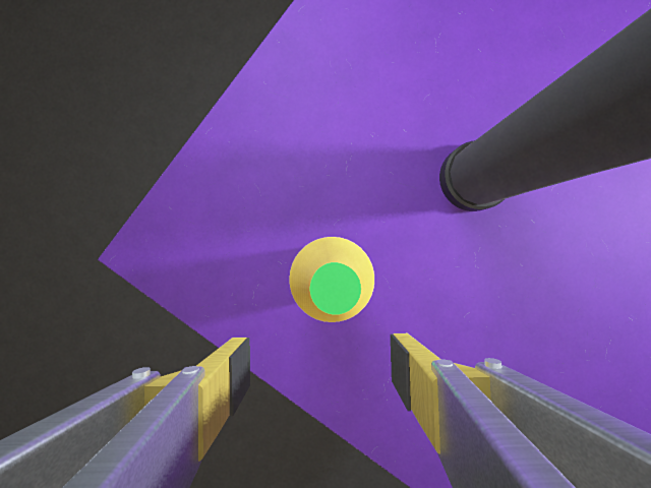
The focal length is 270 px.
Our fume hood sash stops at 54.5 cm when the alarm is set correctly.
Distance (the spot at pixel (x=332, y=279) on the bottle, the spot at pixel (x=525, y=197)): 34.7 cm.
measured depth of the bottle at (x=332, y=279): 15.9 cm.
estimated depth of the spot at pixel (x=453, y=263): 36.2 cm.
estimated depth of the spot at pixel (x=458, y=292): 36.1 cm.
